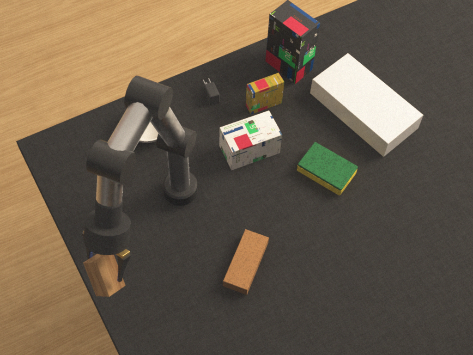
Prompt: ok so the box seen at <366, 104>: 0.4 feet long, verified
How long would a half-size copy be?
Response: 0.2 feet.

